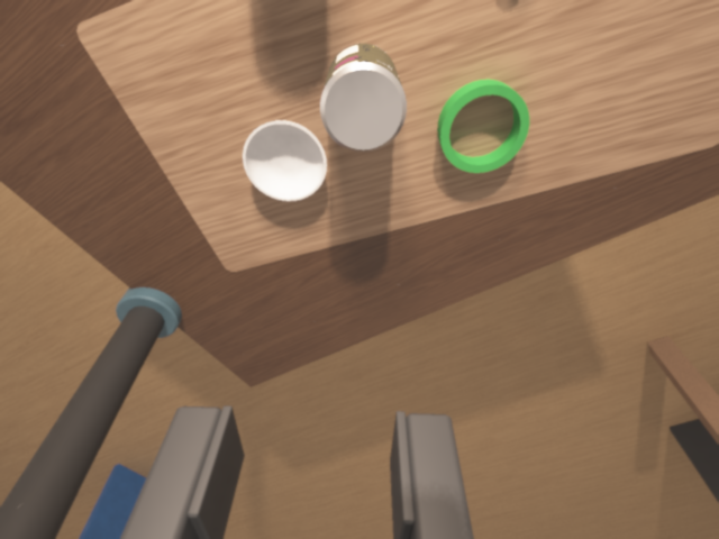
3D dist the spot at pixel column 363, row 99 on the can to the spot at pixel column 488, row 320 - 1.446 metres
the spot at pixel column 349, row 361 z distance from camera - 1.787 metres
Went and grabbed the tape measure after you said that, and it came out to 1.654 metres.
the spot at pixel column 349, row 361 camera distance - 1.654 metres
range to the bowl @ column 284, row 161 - 0.443 metres
